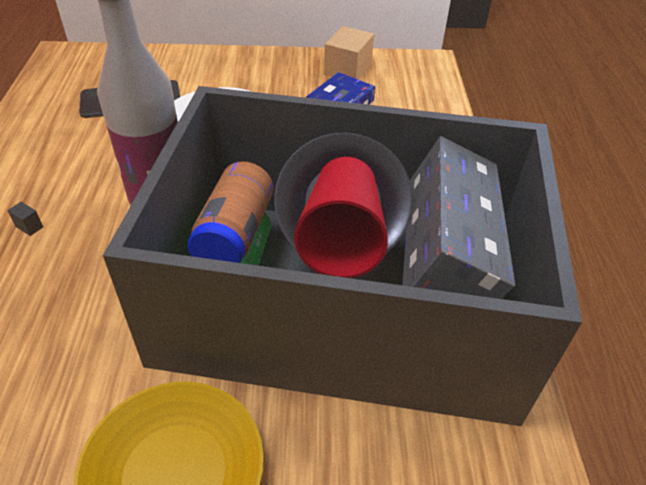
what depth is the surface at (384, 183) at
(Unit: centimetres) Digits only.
61
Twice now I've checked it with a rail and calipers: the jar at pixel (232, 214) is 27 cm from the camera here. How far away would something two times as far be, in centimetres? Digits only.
54
